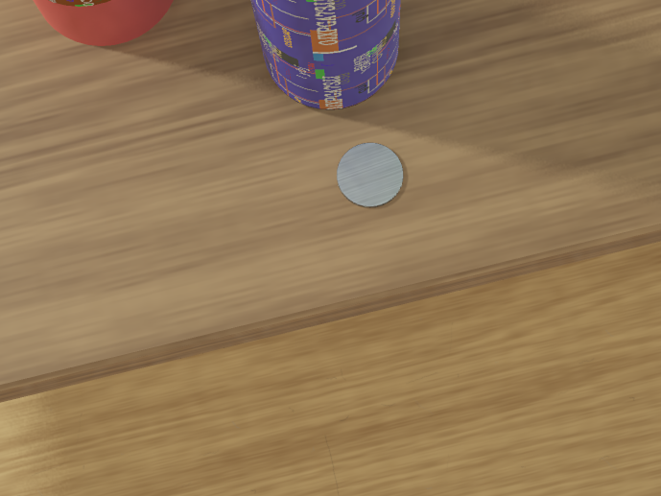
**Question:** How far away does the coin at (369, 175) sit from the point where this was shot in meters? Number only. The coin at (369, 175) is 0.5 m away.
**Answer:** 0.5

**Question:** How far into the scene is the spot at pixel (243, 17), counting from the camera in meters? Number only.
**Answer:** 0.518

